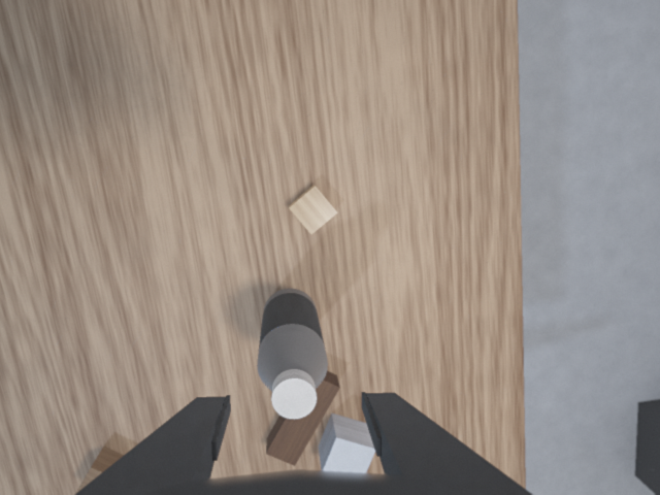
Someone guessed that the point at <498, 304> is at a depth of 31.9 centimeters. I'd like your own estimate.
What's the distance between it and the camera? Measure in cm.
~47.2cm
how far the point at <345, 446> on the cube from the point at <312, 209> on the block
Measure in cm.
~23.6cm
